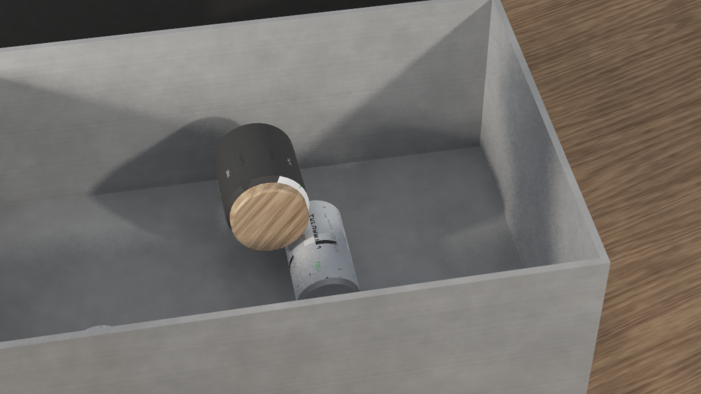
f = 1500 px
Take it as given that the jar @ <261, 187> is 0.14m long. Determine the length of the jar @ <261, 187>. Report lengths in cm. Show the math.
Actual size ≈ 14.0 cm (from the question)
There's nothing to calculate: the length is 14.0 cm.
